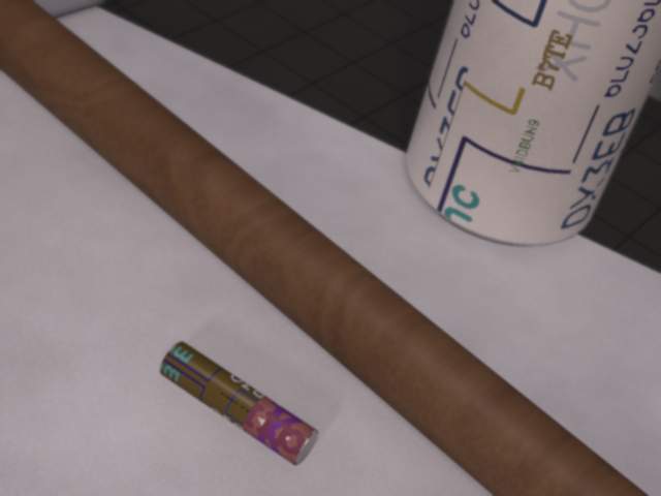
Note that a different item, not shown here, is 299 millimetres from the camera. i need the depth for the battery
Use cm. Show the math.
True size ≈ 4.5 cm
Edge pixels: (166, 354), (310, 450)
Size in pixels = √((310 − 166)² + (450 − 354)²) = 173 px
Focal length ≈ 1160 px
Depth = focal length × true size / size in pixels = 1160 × 4.5 / 173 = 30.2 cm
